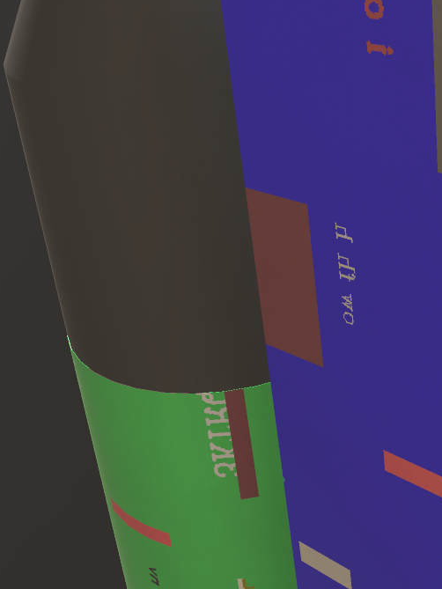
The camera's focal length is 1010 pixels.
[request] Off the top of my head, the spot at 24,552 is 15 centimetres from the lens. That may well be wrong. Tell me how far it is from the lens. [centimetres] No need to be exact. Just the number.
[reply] 83
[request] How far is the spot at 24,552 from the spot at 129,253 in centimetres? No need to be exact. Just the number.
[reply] 66
